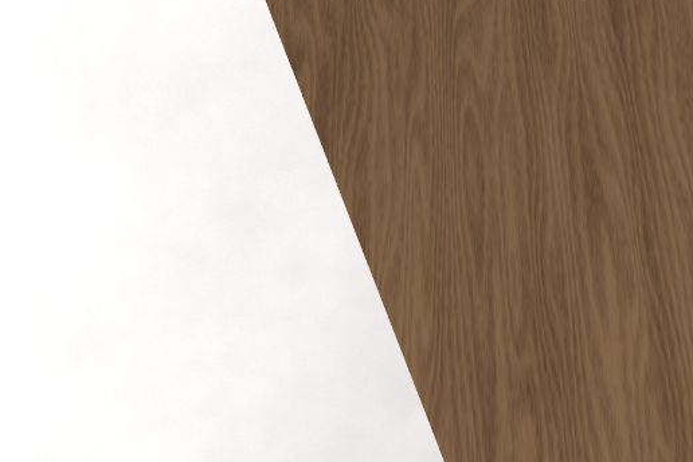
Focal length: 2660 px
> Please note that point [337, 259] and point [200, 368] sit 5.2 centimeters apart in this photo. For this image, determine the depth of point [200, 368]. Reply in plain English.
It's 78.7 centimeters away.
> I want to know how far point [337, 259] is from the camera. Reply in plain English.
That's 78.4 centimeters.
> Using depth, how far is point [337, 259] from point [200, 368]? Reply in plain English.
5.2 centimeters, as you mentioned.
